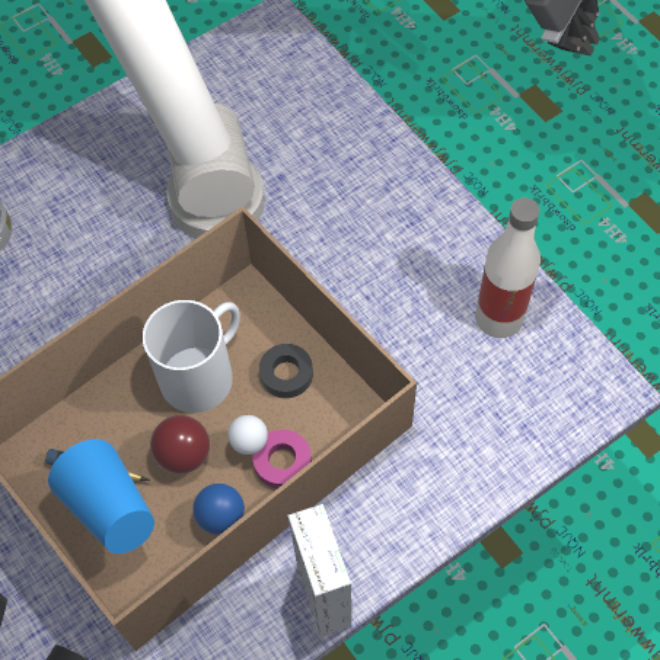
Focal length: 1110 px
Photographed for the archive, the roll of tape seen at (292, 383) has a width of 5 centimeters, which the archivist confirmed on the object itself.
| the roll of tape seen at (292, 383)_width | 5 centimeters |
